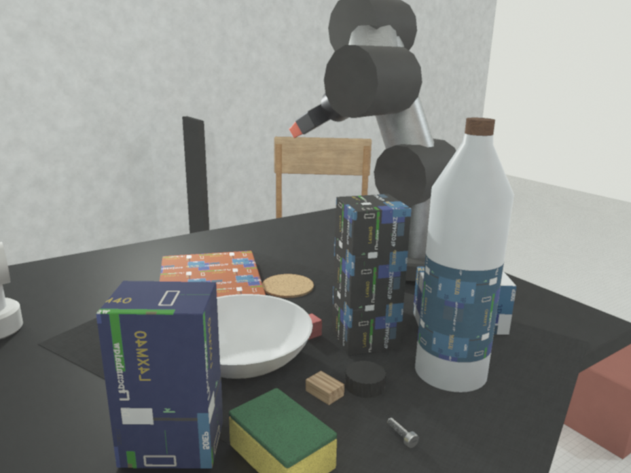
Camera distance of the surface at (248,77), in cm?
328
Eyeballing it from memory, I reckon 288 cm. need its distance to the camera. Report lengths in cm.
328
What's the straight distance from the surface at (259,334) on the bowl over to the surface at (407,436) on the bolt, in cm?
27
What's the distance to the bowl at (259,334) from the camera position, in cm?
72
